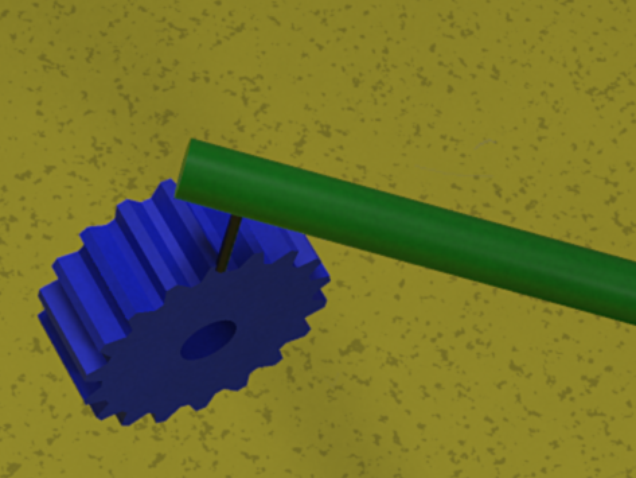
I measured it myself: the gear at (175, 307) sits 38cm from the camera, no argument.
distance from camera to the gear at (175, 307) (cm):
38
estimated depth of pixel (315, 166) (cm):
63.3
